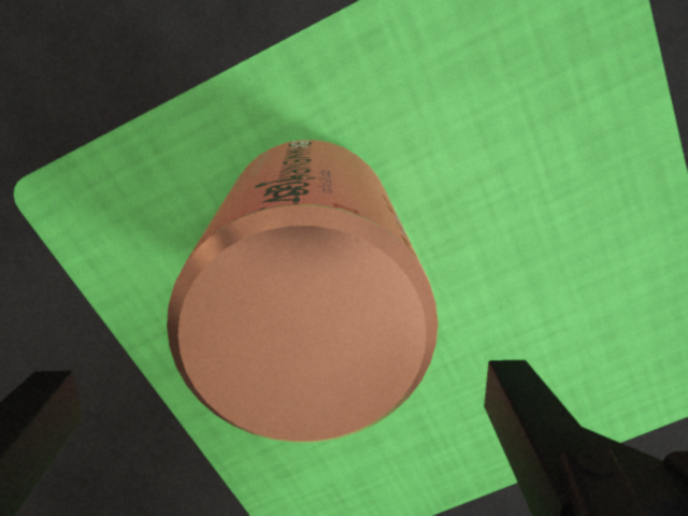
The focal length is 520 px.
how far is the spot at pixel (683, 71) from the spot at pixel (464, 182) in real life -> 103 mm
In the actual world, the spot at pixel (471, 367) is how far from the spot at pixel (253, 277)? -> 178 mm
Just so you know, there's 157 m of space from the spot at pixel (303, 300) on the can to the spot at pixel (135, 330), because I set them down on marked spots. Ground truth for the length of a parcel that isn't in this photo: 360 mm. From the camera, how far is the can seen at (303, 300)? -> 135 mm
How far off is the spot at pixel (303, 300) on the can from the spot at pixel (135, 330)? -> I think there's been a mix-up: it looks like 157 mm, not 157 m.
